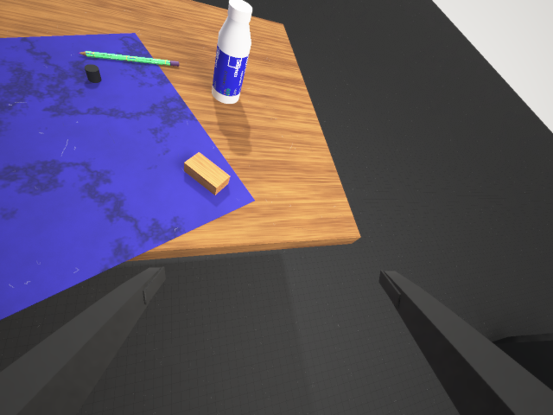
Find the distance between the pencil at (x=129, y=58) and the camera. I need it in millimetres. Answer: 403 mm.
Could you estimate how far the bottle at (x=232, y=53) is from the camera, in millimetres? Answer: 360 mm.
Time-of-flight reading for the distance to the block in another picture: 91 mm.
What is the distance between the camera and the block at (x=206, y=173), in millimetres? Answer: 328 mm.
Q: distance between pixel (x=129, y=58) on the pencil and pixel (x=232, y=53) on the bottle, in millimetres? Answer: 174 mm.
